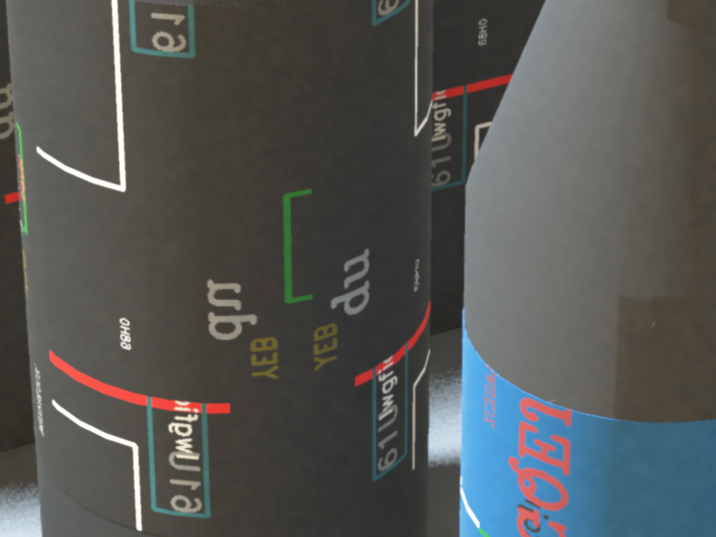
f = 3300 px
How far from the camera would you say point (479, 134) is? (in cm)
Roughly 71.7 centimeters.
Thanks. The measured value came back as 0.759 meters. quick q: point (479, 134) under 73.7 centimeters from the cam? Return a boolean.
false
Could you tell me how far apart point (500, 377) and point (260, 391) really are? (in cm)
I get 8.8 centimeters.
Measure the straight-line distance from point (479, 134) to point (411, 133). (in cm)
I get 14.1 centimeters.
